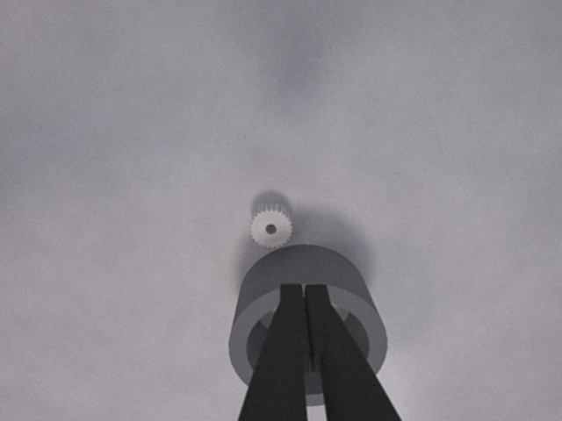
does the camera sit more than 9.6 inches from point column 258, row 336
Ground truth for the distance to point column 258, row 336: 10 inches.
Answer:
Yes
